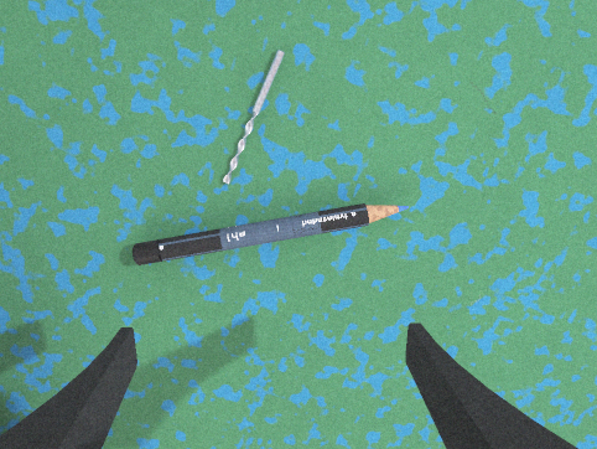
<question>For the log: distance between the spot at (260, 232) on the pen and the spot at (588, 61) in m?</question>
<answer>0.145</answer>
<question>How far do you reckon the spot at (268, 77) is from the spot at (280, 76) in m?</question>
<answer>0.006</answer>
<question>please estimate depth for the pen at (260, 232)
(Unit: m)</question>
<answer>0.176</answer>
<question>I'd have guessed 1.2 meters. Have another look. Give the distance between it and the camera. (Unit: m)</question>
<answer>0.176</answer>
